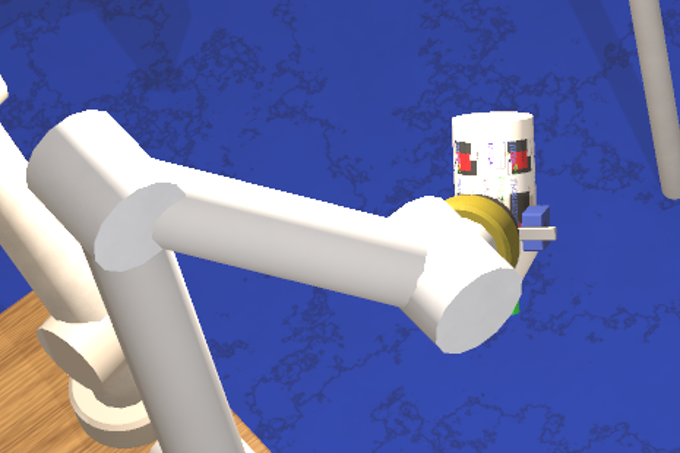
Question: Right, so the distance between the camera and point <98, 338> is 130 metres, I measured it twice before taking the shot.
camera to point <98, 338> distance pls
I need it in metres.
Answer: 130 metres can't be right. It looks like about 2.9 metres.

